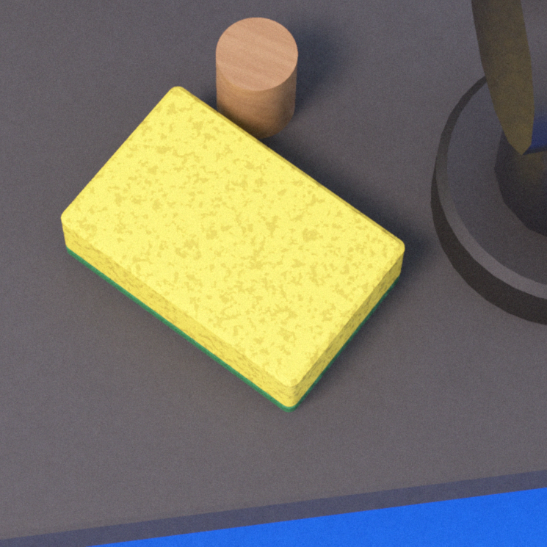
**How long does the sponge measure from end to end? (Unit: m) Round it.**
~0.12 m

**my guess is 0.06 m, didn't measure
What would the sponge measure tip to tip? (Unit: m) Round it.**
~0.12 m

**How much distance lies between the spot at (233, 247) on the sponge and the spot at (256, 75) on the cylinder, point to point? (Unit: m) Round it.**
~0.07 m

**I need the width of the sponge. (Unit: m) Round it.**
~0.08 m

